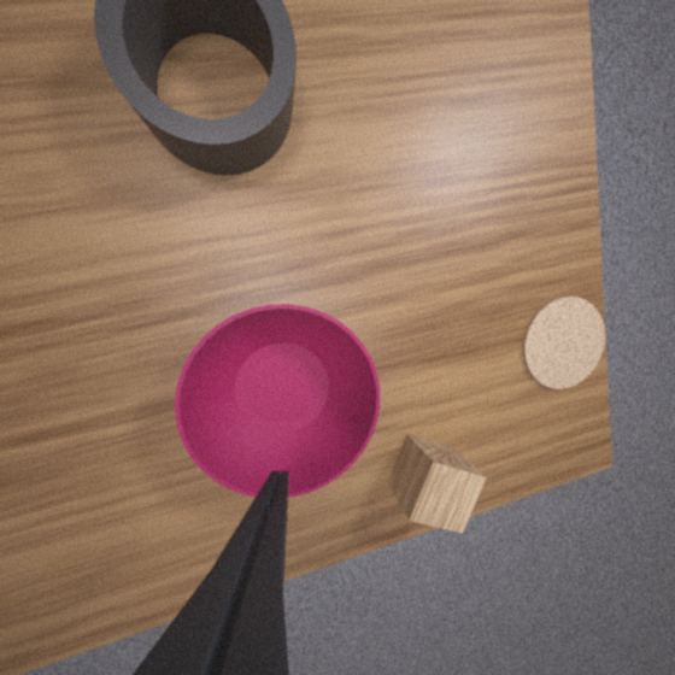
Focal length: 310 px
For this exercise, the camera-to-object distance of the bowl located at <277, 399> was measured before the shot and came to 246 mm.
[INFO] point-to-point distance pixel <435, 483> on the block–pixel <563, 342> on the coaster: 181 mm.
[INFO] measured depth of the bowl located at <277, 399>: 246 mm.
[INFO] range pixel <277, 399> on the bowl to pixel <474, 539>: 1357 mm.
